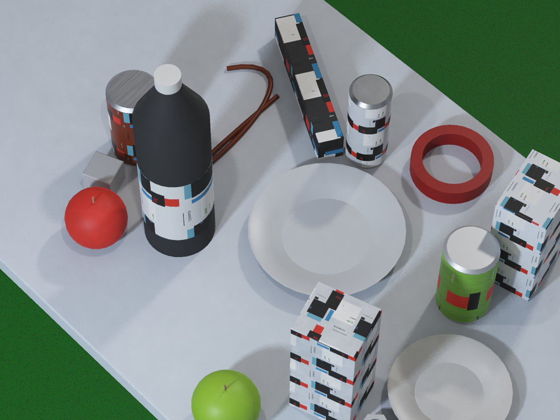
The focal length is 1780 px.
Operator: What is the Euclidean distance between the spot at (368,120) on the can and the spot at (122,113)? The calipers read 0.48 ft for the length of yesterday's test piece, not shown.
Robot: 1 ft.
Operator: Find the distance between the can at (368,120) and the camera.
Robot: 7.1 ft.
